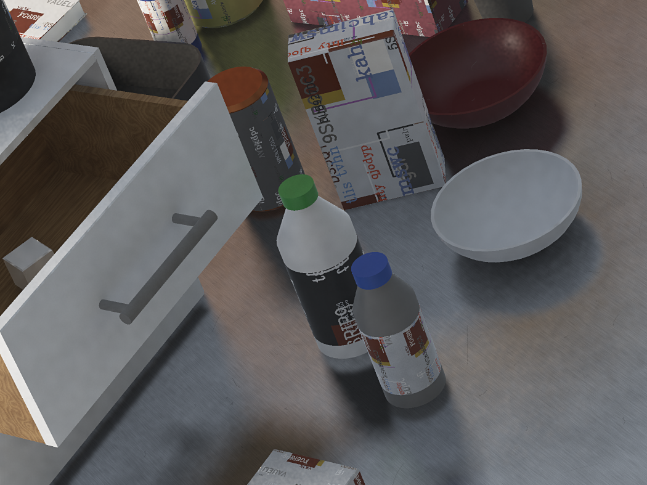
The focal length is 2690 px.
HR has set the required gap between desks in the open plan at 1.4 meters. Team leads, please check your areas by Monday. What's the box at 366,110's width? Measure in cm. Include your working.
Distance from the camera ~ 235.0 cm
Edge pixels: (313, 129), (421, 91)
Span in pixels = sqrt((421 - 313)**2 + (129 - 91)**2) = 114 px
Physical span = distance from the camera * span in pixels / focal length = 235.0 * 114 / 2690 = 10.0 cm
